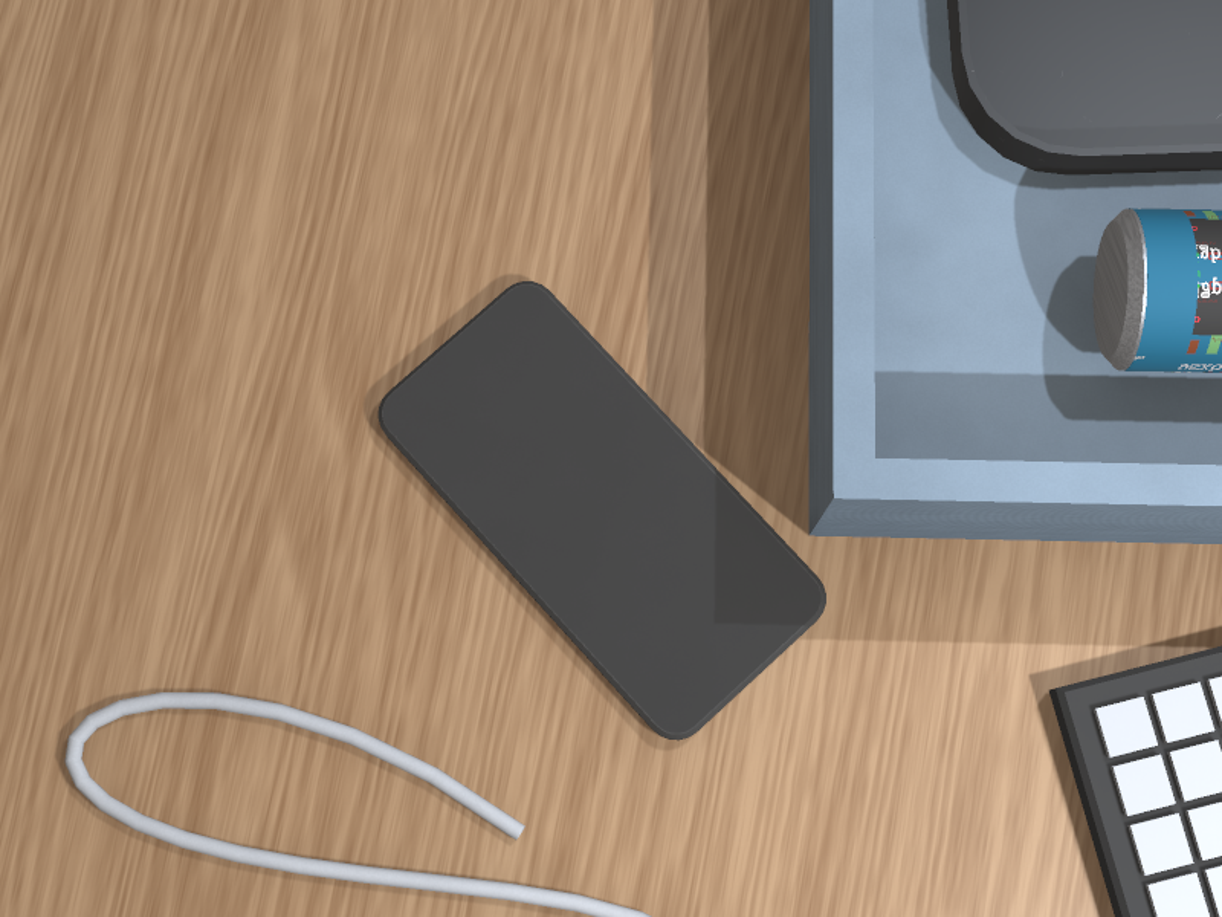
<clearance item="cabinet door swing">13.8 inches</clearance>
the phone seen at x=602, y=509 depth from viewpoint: 24.9 inches.
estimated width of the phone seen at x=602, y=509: 2.9 inches.
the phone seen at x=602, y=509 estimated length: 6 inches.
